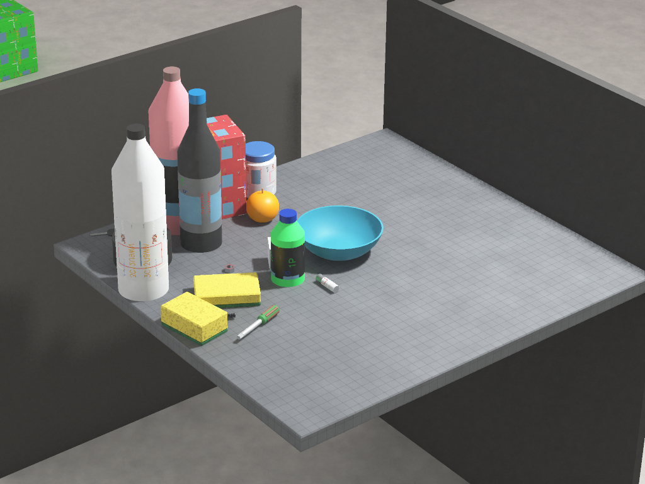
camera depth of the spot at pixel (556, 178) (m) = 3.2
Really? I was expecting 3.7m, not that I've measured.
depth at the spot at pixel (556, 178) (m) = 3.2
